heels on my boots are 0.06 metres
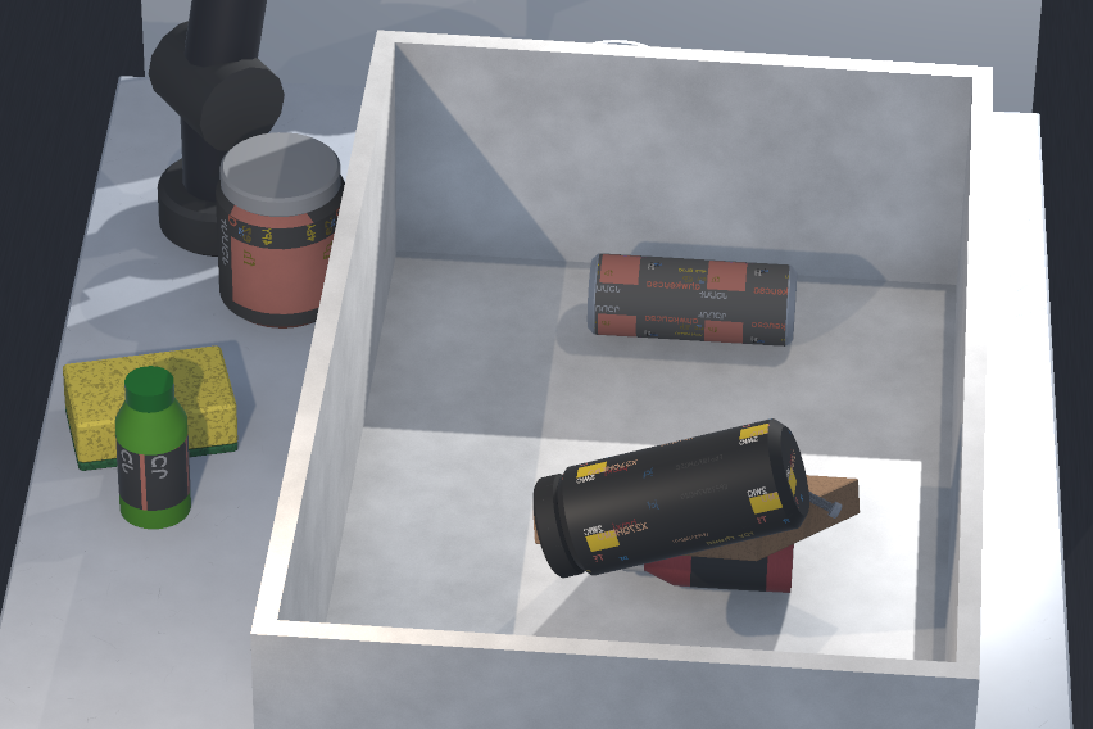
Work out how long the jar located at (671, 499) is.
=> 0.16 metres
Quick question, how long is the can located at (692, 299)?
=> 0.13 metres
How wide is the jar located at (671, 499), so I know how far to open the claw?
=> 0.06 metres
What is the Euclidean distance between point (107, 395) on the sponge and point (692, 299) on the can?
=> 0.38 metres
